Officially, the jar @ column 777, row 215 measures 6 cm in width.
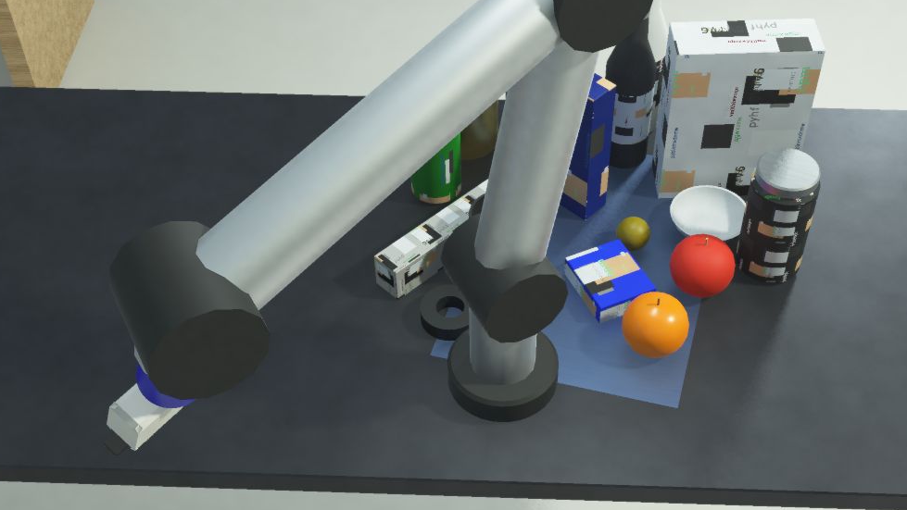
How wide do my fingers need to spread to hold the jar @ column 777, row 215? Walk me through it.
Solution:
Real size = 6.0 cm (from the question)
No estimate is needed, so the answer is 6.0 cm.
